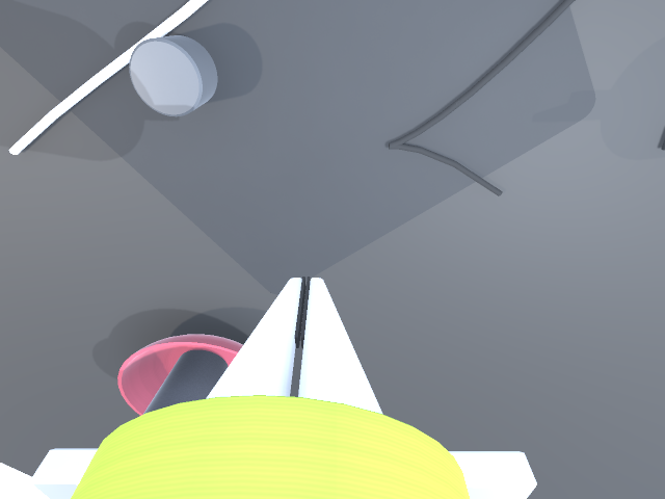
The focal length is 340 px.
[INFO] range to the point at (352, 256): 25.7 centimeters
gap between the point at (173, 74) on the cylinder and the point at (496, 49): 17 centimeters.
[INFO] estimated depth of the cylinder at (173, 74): 17 centimeters
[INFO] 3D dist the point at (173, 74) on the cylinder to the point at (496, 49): 17 centimeters
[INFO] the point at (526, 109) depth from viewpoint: 20.4 centimeters
